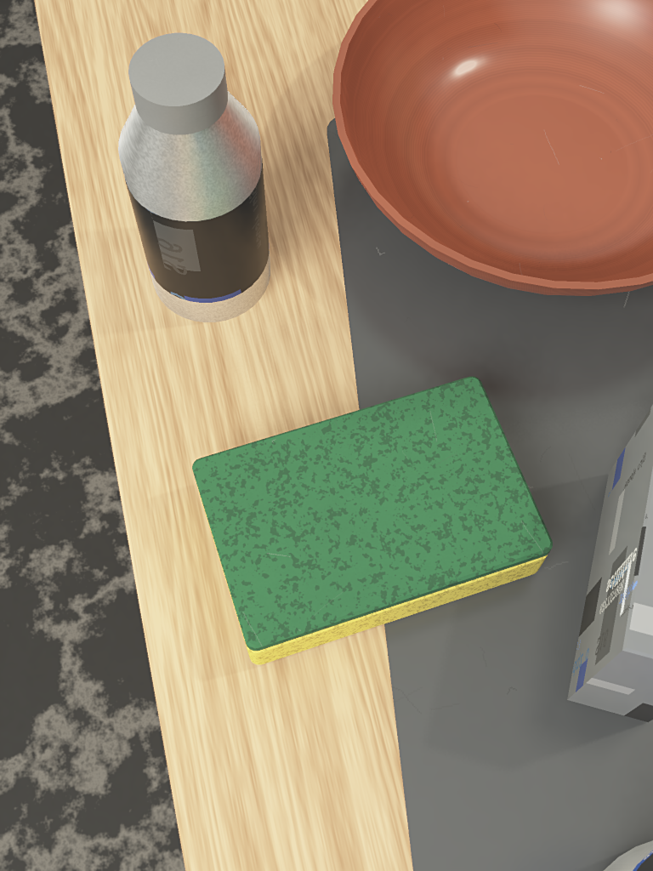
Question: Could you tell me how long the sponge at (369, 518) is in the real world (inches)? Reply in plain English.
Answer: Estimated 4.2 inches.

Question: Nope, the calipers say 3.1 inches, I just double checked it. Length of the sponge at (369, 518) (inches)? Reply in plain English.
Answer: 3.1 inches end to end.

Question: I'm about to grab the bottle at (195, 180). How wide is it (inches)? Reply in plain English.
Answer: 1.3 inches wide.

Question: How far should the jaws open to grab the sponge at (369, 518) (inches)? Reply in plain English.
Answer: 2.1 inches

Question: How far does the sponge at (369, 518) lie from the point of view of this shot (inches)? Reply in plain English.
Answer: 10.4 inches.

